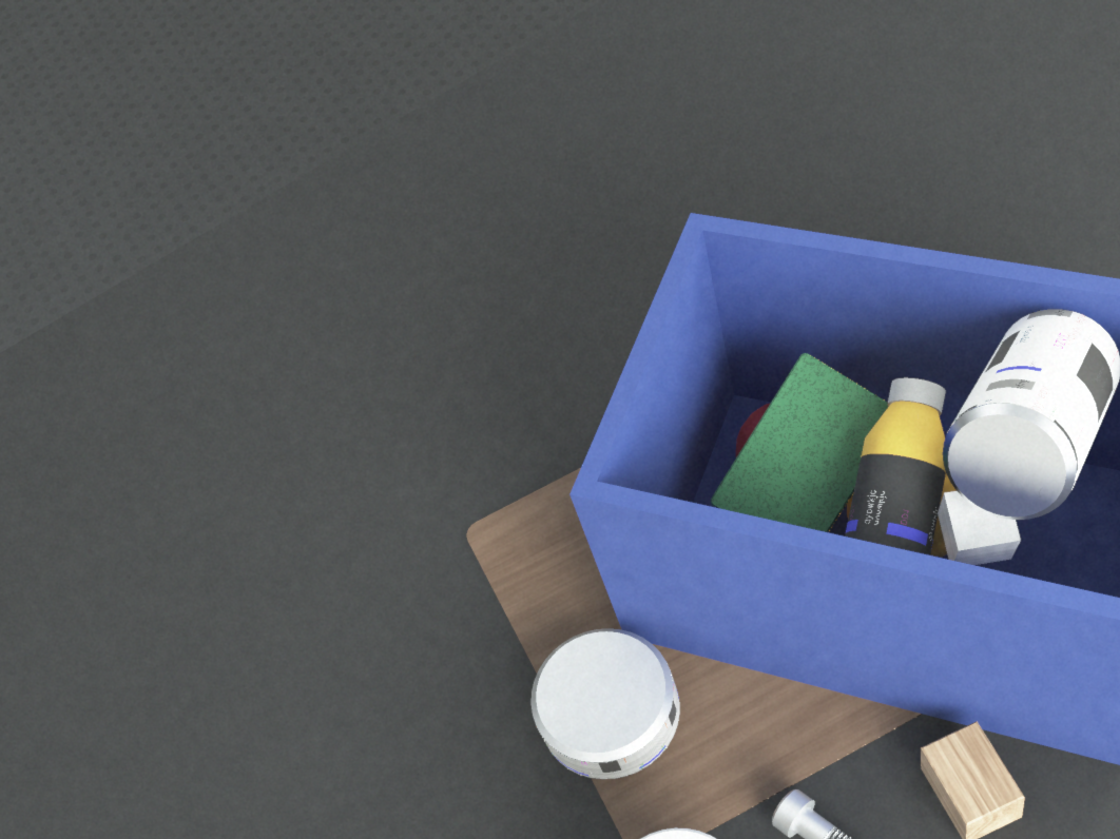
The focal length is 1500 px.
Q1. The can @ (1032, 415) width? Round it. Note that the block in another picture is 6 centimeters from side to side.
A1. ~6 centimeters.

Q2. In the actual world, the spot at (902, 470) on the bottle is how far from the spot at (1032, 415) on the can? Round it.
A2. ~10 centimeters.

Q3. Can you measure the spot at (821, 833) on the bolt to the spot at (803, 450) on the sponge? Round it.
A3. ~22 centimeters.

